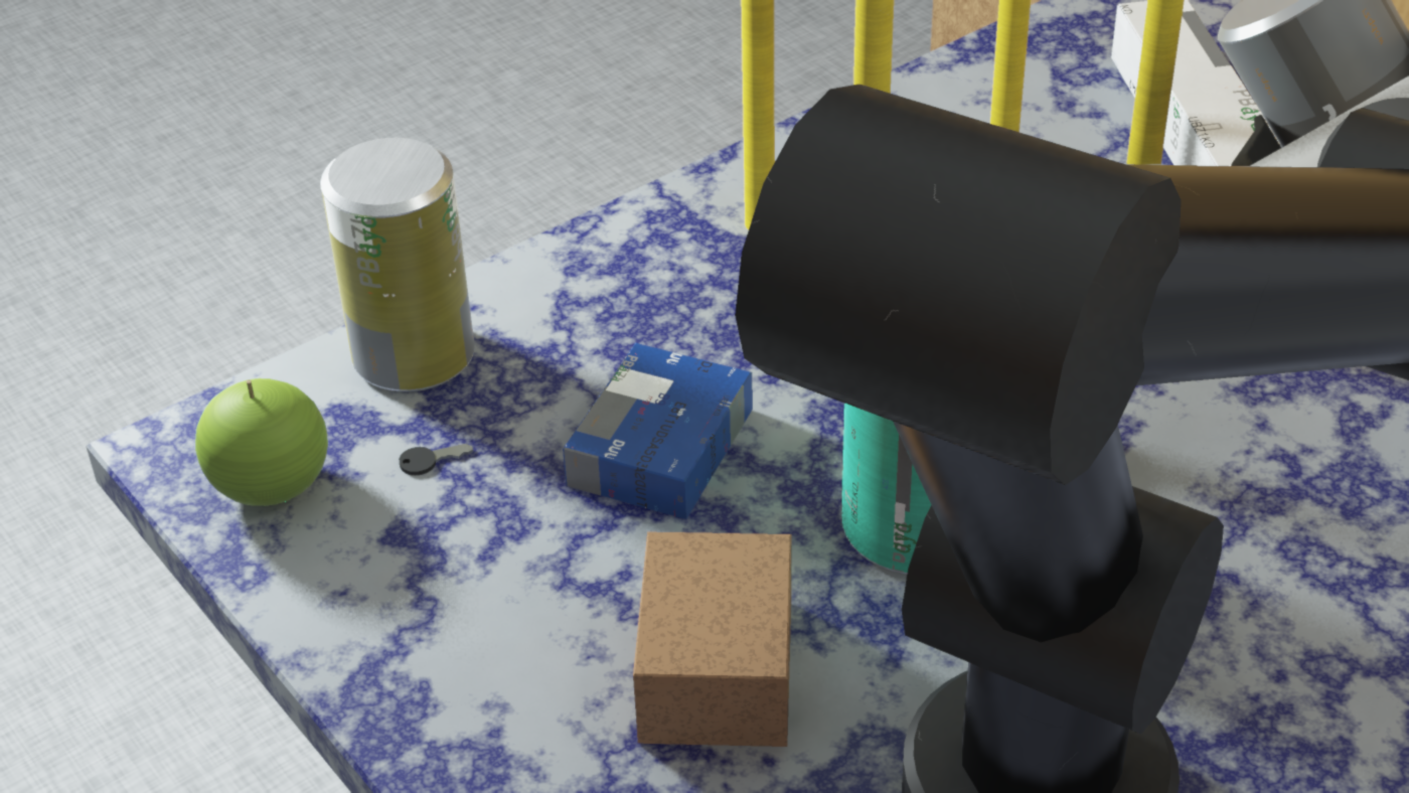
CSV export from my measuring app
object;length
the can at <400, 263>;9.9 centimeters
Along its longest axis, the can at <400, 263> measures 9.9 centimeters.
